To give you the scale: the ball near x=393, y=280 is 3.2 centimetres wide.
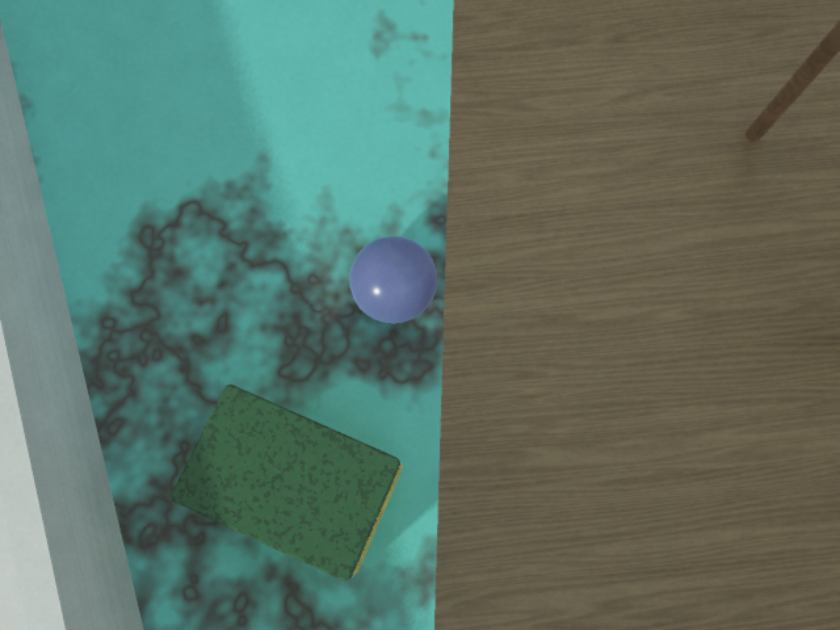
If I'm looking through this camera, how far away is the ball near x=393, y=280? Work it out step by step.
Real size = 3.2 cm (as stated)
Opposite edges: (349, 279), (436, 279)
Size in the image = 436 − 349 = 87 px
Focal length ≈ 760 px
Depth = focal length × real size ÷ size in the image = 760 × 3.2 ÷ 87 = 28.0 cm
